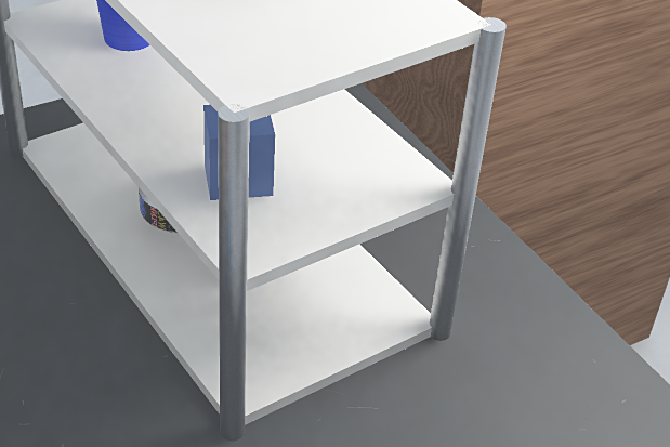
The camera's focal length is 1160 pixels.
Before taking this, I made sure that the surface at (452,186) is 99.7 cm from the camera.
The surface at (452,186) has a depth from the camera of 99.7 cm.
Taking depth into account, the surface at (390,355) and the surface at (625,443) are 22.3 cm apart.
